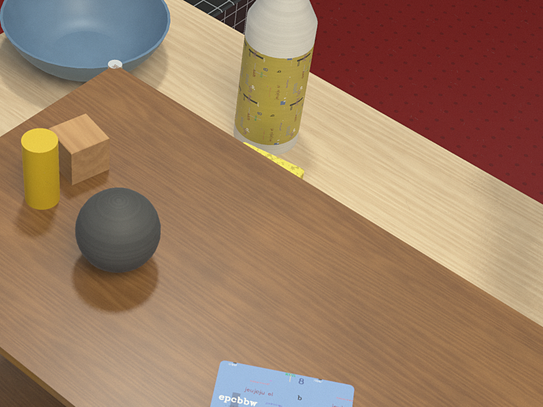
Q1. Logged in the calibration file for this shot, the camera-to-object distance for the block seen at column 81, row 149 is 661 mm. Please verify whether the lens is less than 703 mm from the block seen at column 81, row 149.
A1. yes

